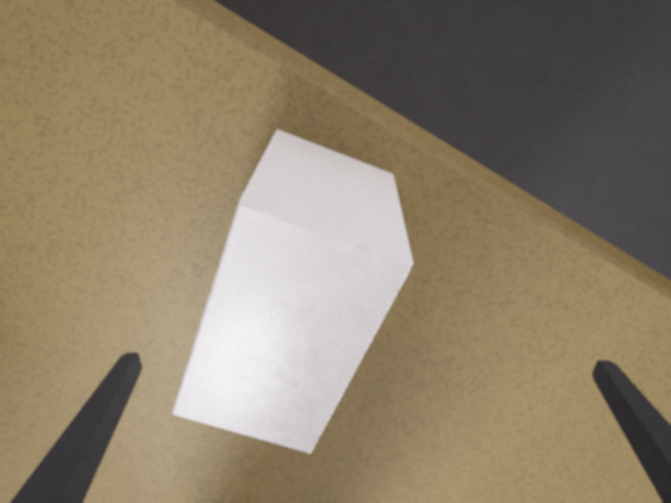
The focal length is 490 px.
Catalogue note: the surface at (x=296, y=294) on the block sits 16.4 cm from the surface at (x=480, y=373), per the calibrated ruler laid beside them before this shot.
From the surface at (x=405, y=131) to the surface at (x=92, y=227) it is 15.7 cm.
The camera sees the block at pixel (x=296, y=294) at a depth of 15.4 cm.
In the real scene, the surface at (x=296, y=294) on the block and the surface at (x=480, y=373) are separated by 16.4 cm, point to point.
